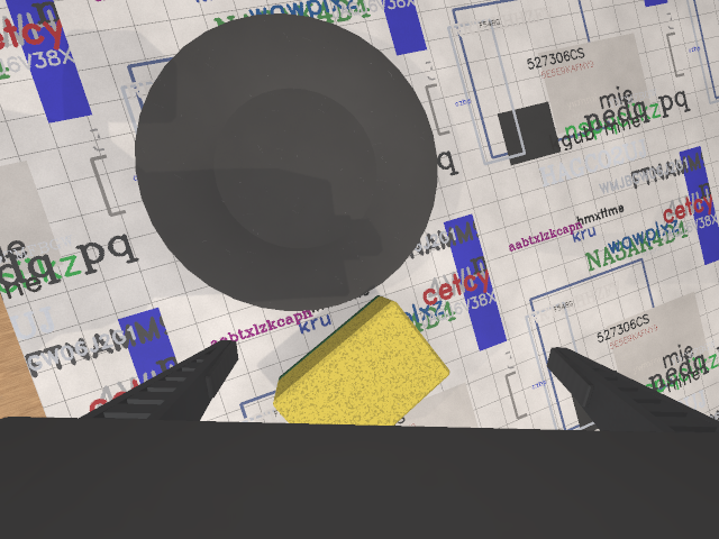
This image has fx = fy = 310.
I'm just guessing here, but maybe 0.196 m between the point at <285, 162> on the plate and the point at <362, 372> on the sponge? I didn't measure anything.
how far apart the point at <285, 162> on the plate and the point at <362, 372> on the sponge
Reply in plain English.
The 3D distance between the point at <285, 162> on the plate and the point at <362, 372> on the sponge comes to 0.141 m.
